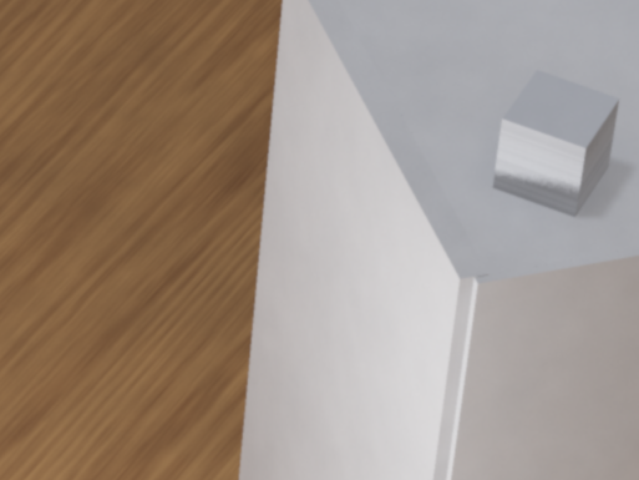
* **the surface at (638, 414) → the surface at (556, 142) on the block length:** 0.4 feet
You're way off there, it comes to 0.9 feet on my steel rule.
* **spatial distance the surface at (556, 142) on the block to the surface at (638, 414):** 0.9 feet
